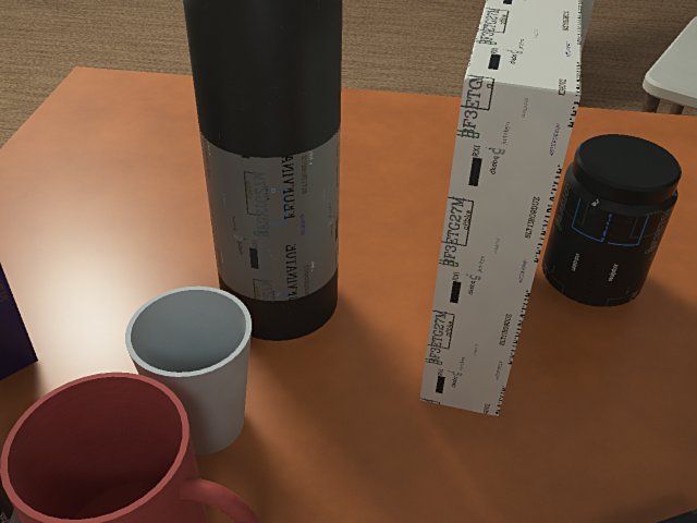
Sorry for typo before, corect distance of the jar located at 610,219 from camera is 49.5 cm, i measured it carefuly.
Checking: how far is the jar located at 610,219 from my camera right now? 49.5 cm.
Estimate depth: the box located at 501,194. 36.3 cm.
